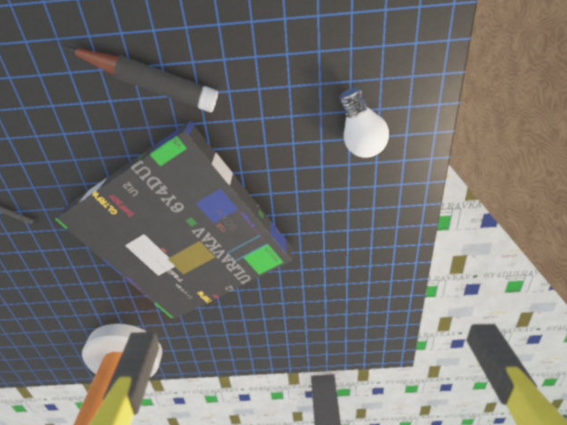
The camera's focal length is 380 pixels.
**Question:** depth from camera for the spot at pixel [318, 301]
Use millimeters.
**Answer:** Roughly 435 millimeters

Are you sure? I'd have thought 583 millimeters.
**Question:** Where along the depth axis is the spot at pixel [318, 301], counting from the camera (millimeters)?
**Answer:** Roughly 435 millimeters

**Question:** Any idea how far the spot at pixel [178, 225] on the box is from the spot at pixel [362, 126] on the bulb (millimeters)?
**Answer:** Roughly 183 millimeters

